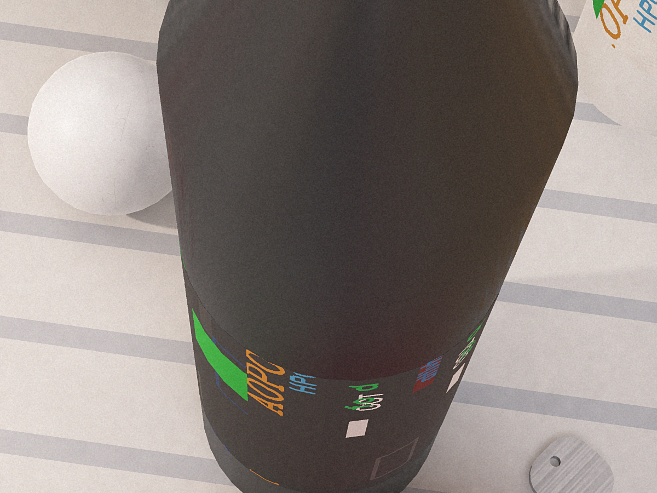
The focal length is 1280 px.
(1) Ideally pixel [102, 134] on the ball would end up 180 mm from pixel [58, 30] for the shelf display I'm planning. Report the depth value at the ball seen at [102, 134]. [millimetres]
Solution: 455 mm.
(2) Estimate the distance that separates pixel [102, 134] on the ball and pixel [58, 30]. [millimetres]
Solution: 106 mm.
